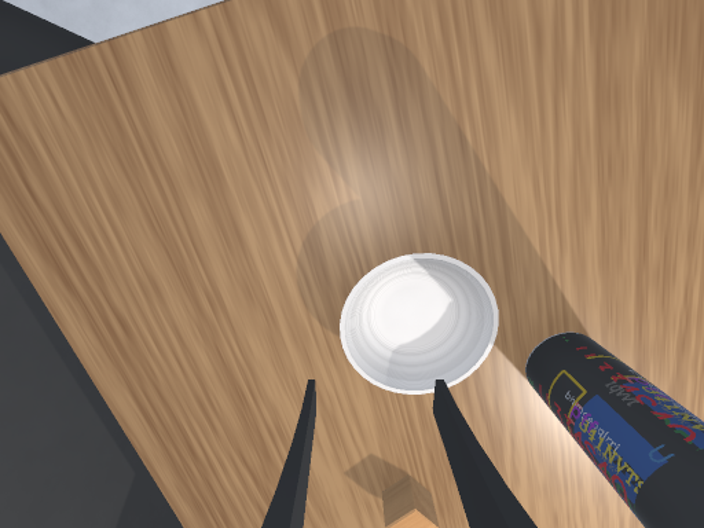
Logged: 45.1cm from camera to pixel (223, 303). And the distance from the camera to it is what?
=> 45.1cm.
